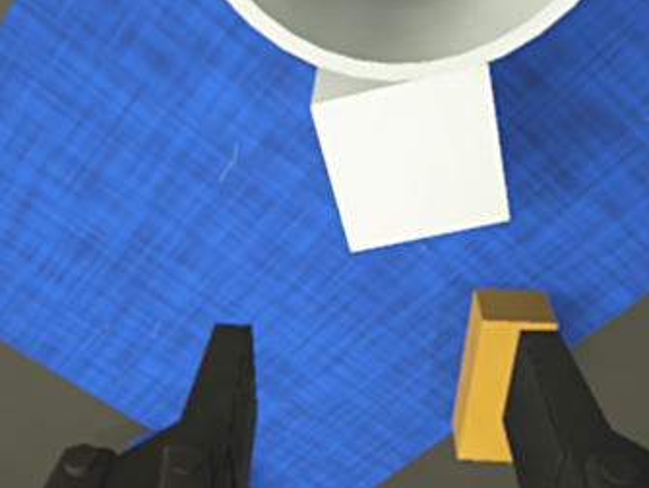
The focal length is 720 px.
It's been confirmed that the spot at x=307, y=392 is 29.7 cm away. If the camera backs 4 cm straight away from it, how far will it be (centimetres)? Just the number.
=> 33.7
